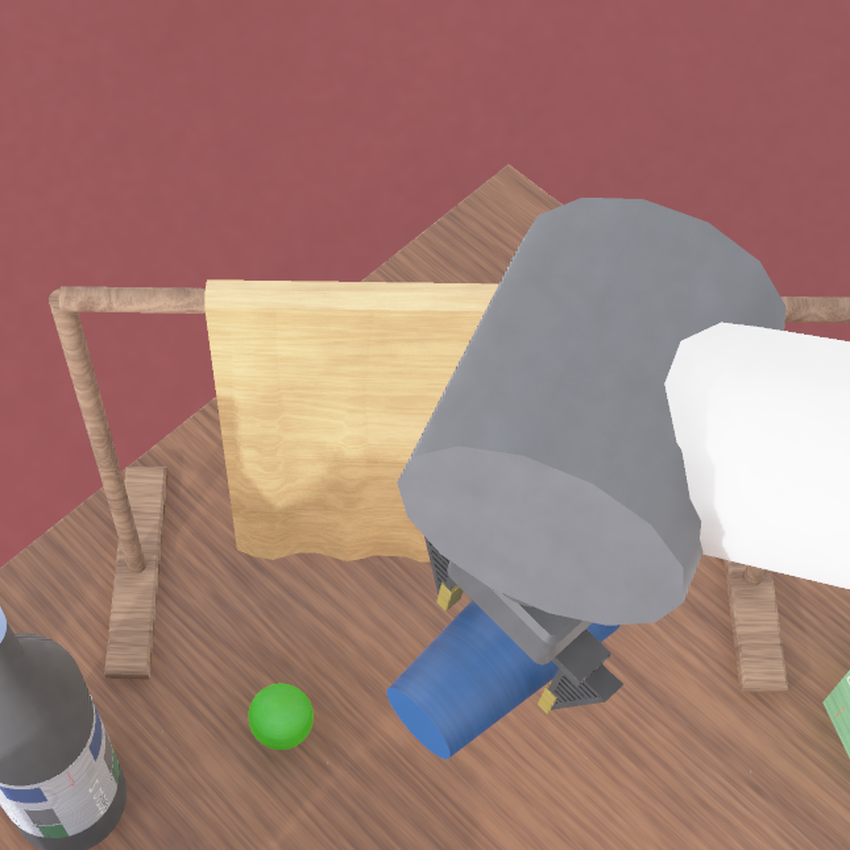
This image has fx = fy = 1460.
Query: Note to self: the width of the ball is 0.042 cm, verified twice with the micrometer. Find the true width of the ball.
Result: I think there's been a mix-up: it looks like 0.042 metres, not 0.042 cm.
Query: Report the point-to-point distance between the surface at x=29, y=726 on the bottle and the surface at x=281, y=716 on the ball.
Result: 0.218 metres
